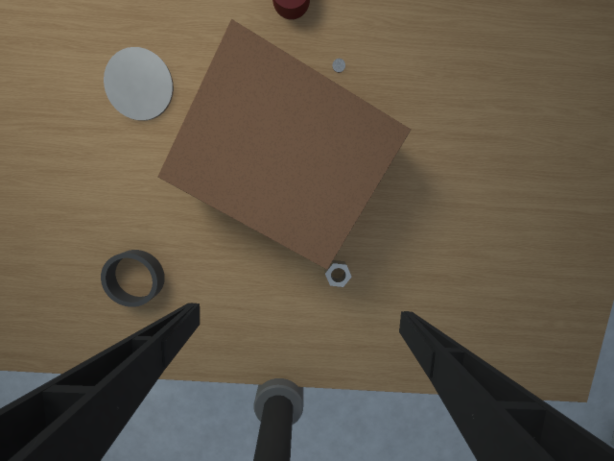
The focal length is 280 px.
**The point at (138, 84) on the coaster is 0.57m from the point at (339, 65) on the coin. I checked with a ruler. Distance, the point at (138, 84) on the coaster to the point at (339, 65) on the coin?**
0.57m

